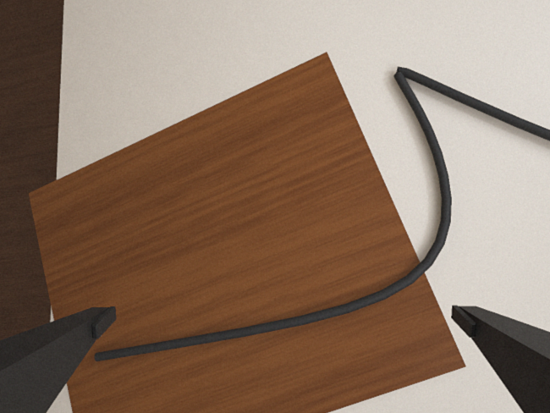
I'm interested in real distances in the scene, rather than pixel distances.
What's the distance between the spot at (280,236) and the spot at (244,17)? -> around 0.19 m
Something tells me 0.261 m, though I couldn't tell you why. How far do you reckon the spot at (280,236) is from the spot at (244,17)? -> around 0.19 m
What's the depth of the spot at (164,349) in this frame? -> around 0.332 m
